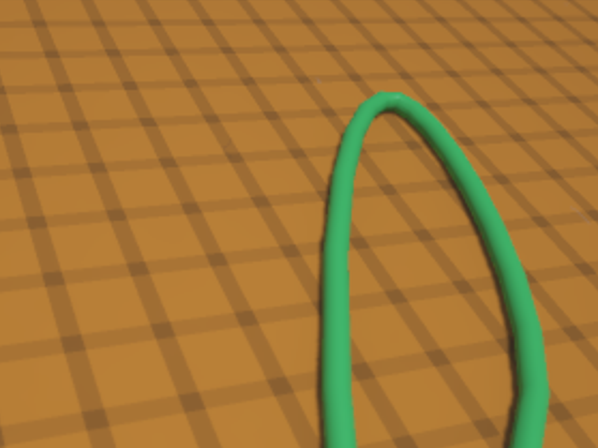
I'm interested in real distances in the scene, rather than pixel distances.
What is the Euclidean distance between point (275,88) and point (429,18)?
I'd say 0.091 m.
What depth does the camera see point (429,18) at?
I'd say 0.3 m.
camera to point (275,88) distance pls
Somewhere near 0.234 m.
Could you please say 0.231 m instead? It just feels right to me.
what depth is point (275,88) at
Maybe 0.234 m.
